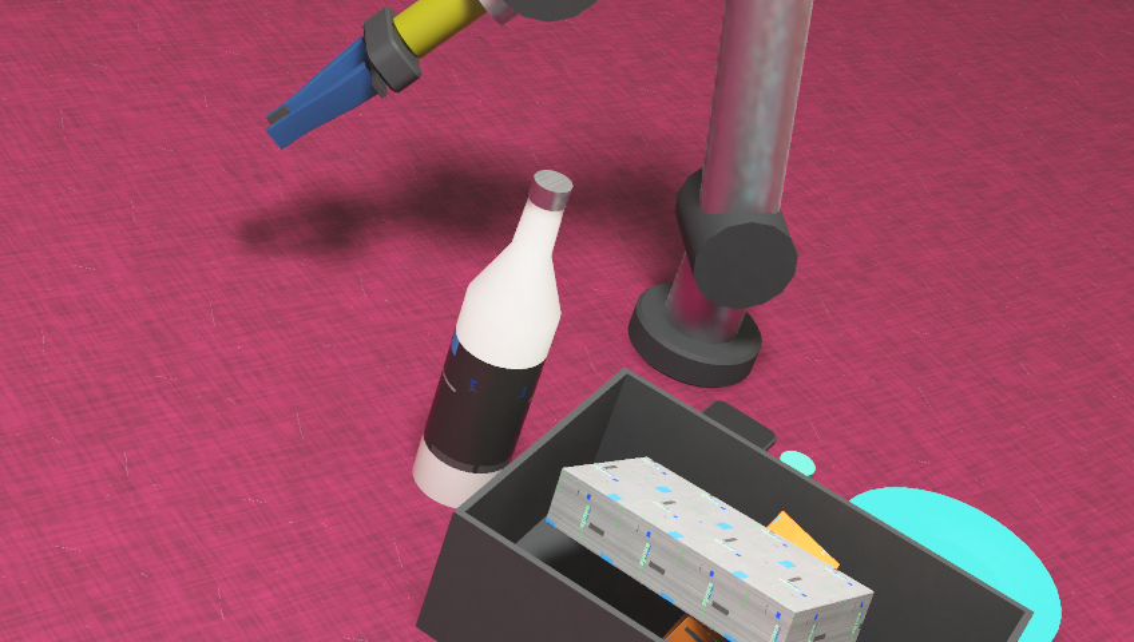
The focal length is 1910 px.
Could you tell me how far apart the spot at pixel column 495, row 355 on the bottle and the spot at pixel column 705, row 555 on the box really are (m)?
around 0.24 m
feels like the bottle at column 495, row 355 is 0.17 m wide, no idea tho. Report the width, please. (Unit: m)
around 0.07 m
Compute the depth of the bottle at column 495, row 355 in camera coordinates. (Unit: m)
around 1.47 m
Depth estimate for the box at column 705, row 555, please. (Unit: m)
around 1.36 m
